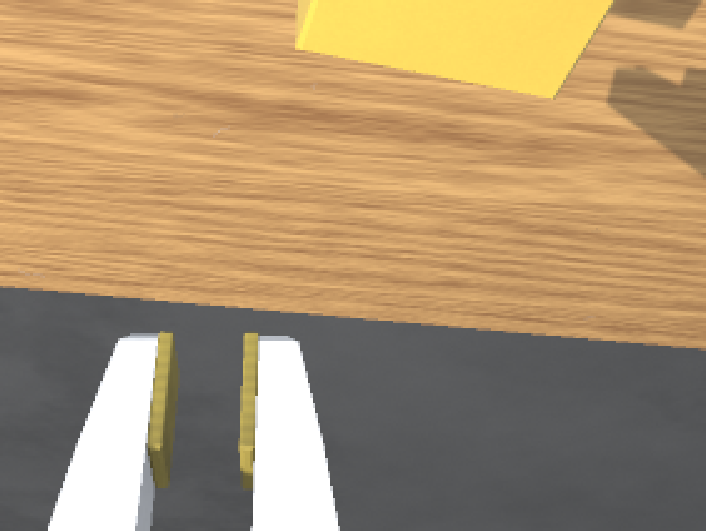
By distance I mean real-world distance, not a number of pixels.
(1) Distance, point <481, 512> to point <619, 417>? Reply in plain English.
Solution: approx 8.9 centimeters
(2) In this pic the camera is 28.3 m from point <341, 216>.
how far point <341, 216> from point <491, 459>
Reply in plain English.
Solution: About 15.4 centimeters.
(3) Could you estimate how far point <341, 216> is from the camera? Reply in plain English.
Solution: About 28.3 centimeters, going by the photo. Is 28.3 m a typo?
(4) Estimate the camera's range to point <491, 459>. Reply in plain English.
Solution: That's 40.2 centimeters.
